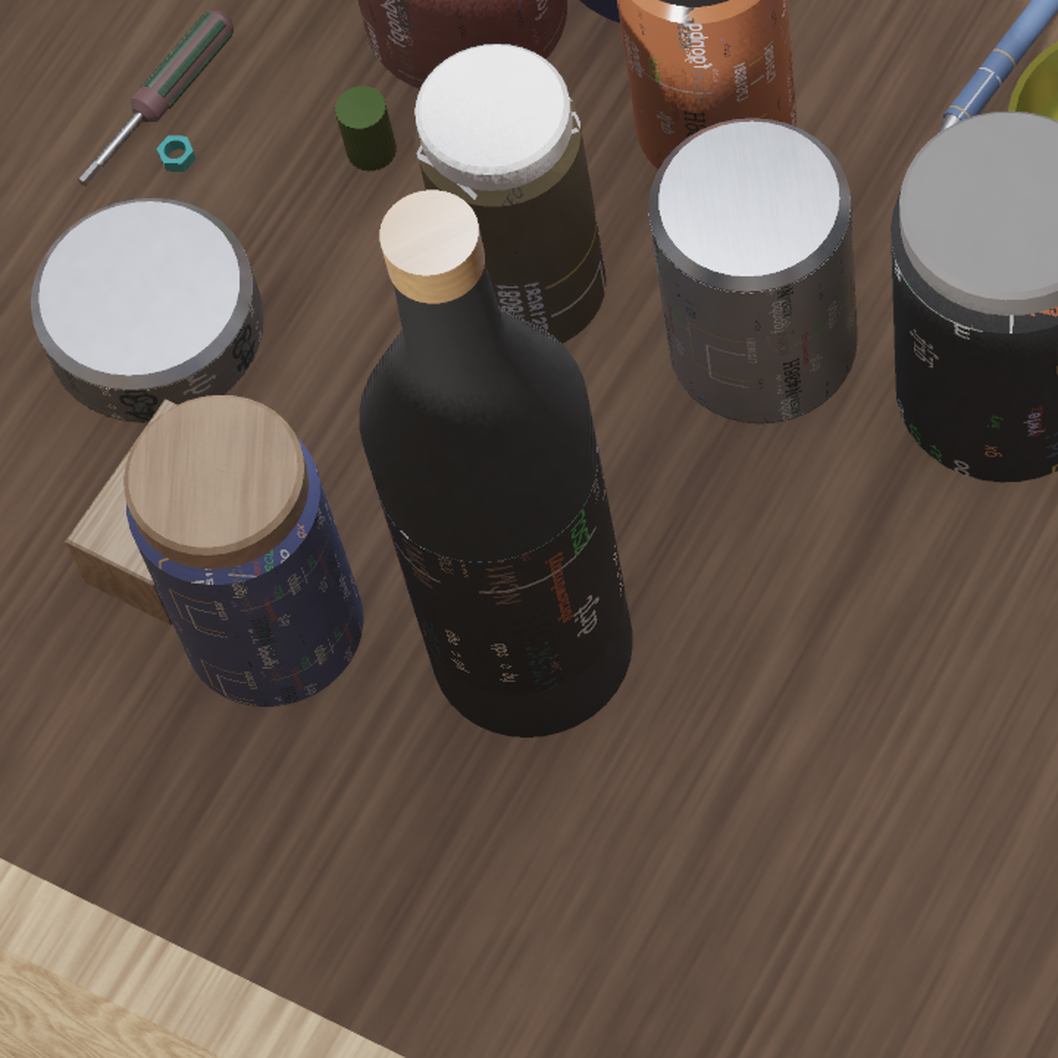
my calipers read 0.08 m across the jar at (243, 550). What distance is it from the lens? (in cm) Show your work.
Real span ≈ 8.0 cm (given)
Edges: (157, 590), (329, 511)
Apparent span = √((329 - 157)² + (590 - 511)²) = 189 px
Focal length ≈ 3680 px
Distance from the camera = focal length × real span / apparent span = 3680 × 8.0 / 189 = 155.8 cm
